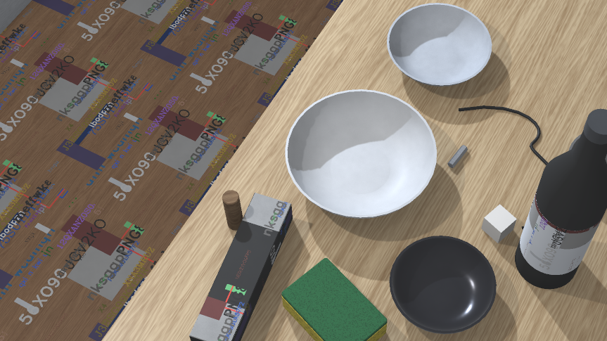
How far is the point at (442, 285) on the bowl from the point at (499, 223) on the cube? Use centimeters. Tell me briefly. 10.2 cm or so.
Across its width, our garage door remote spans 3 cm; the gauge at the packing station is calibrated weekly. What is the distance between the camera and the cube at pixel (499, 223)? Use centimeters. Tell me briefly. Maybe 116.5 cm.
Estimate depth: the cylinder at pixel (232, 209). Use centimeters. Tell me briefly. Somewhere near 115.8 cm.
